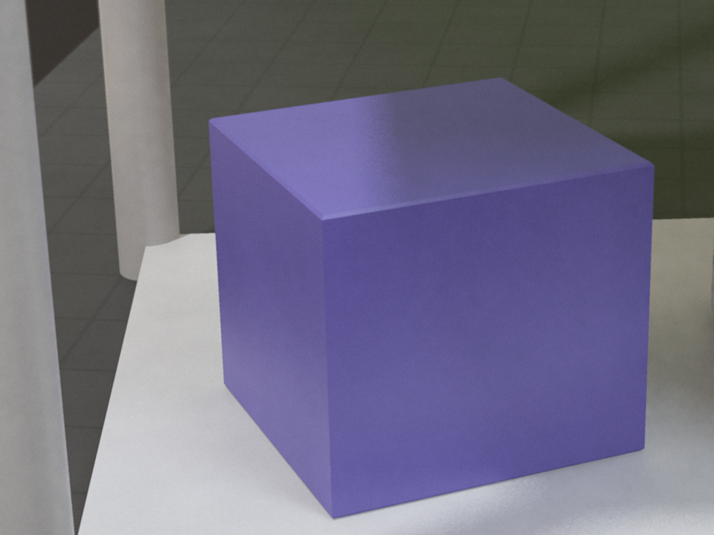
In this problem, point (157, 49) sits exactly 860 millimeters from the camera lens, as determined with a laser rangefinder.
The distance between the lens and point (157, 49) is 860 millimeters.
